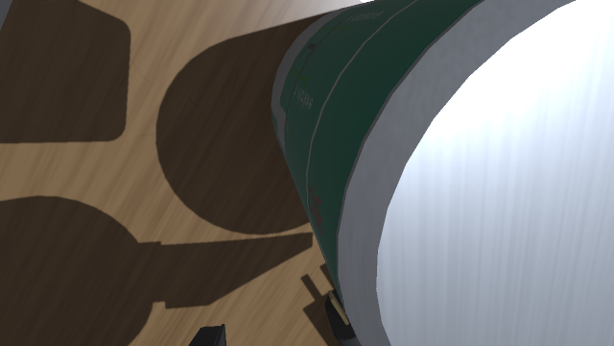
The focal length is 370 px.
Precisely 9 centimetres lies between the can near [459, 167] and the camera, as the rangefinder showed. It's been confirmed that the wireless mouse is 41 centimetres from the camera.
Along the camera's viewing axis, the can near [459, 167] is 9 centimetres out.
